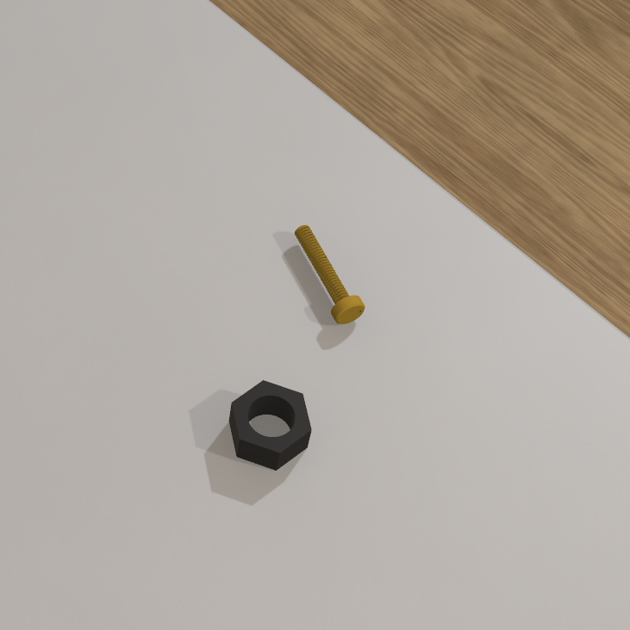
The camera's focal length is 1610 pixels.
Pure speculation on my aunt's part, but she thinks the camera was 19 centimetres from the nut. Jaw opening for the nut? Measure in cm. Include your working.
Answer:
Distance ≈ 35.1 cm
Edges: (230, 412), (308, 438)
Apparent span = √((308 - 230)² + (438 - 412)²) = 82 px
Actual span = distance × apparent span / focal length = 35.1 × 82 / 1610 = 1.8 cm
